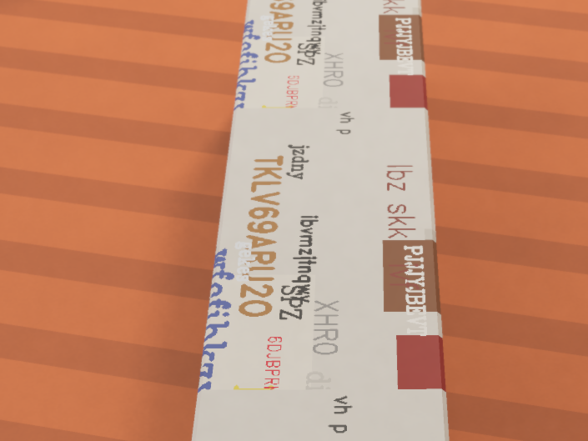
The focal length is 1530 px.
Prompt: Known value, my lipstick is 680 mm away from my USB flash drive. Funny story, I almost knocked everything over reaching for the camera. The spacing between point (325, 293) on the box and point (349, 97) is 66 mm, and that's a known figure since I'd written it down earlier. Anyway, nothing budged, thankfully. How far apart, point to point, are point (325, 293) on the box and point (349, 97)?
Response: Measured point to point, point (325, 293) on the box and point (349, 97) are 66 mm apart.

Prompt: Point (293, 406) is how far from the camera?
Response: Point (293, 406) has a depth from the camera of 246 mm.

